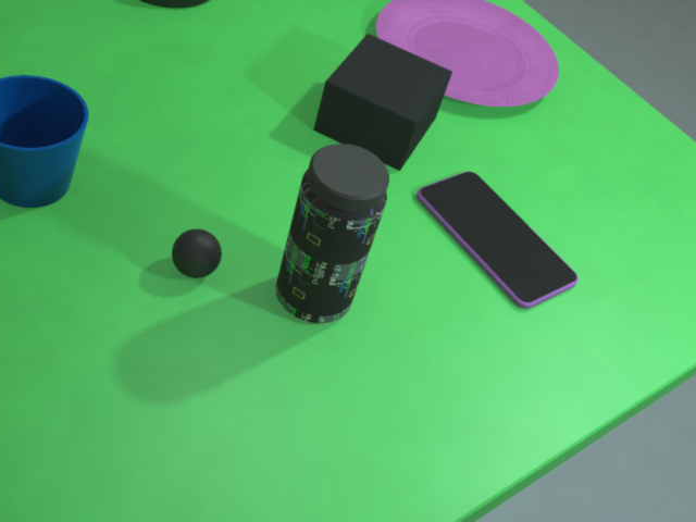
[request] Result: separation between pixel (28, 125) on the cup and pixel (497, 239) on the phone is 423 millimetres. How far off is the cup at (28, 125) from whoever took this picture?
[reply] The range from the camera to the cup at (28, 125) is 817 millimetres.
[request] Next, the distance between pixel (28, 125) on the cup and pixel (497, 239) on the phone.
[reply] Measured point to point, pixel (28, 125) on the cup and pixel (497, 239) on the phone are 423 millimetres apart.
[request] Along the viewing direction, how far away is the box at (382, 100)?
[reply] Relative to the camera, the box at (382, 100) sits at a depth of 898 millimetres.
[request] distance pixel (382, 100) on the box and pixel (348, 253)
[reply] The straight-line distance between pixel (382, 100) on the box and pixel (348, 253) is 234 millimetres.
